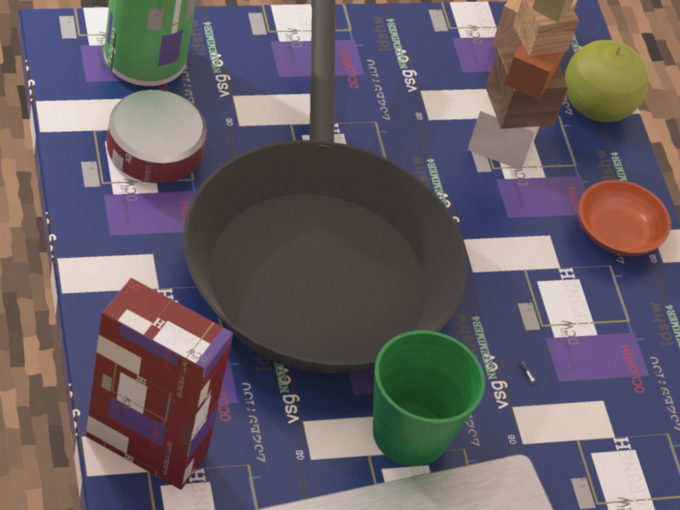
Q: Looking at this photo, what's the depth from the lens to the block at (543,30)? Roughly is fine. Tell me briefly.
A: 1.7 meters.
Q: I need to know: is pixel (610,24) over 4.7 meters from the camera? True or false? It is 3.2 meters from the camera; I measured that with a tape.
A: False.
